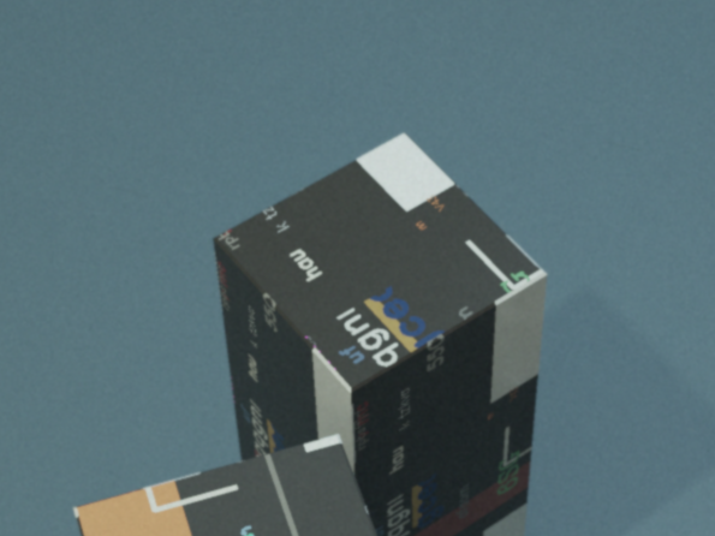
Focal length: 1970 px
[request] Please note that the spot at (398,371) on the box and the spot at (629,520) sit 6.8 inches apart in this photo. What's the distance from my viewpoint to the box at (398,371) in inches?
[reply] 16.6
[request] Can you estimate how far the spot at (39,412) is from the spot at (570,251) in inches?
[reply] 6.9
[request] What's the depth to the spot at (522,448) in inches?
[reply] 19.1
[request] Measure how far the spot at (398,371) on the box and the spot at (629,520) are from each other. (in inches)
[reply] 6.8
